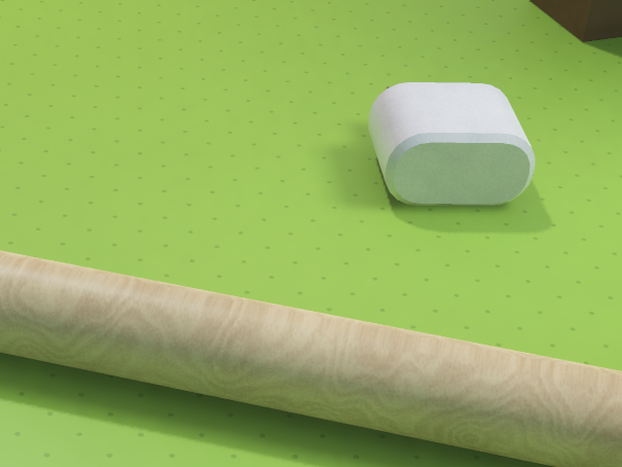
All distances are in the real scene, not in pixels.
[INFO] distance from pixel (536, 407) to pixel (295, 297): 8.6 centimetres
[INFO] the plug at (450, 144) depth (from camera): 41.9 centimetres
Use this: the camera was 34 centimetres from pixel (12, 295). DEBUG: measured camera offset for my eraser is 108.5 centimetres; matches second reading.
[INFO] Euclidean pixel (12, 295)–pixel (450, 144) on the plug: 14.4 centimetres
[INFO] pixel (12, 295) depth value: 34 centimetres
